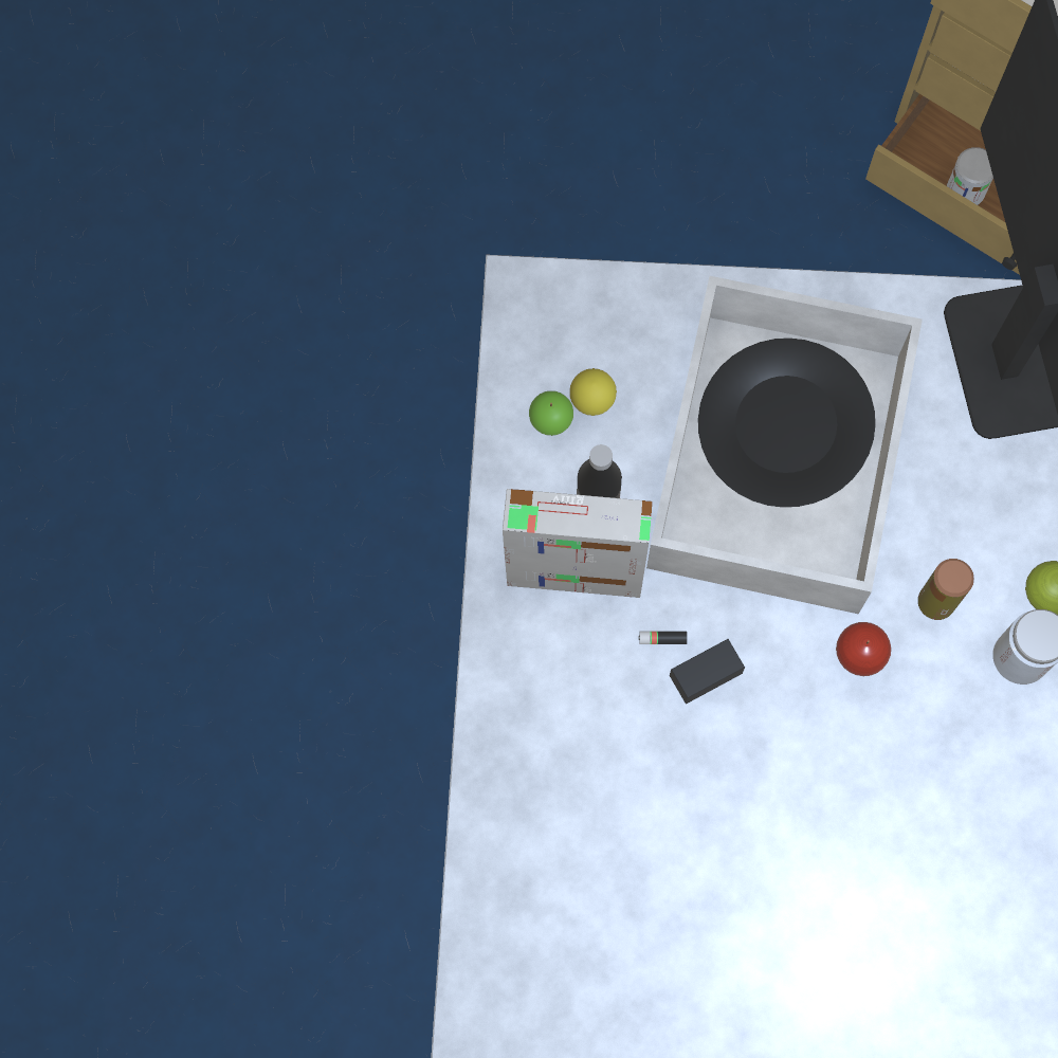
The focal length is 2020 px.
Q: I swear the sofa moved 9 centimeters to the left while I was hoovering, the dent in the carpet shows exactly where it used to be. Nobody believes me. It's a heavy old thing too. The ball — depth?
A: 282 centimeters
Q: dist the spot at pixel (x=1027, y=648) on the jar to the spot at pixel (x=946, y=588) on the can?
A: 13 centimeters
